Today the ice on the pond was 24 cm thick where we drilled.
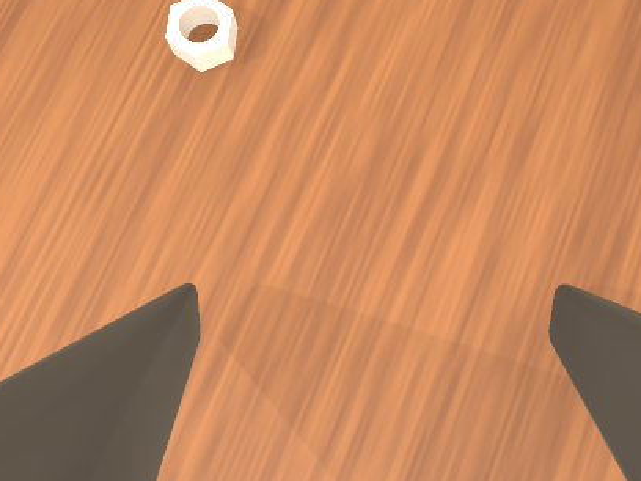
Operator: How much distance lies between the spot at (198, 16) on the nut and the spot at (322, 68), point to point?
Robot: Around 2.9 cm
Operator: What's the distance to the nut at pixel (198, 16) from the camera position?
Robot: Around 13.4 cm
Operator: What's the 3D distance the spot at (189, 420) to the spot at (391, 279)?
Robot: Around 4.7 cm
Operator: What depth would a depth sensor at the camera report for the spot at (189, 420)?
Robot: Around 11.9 cm
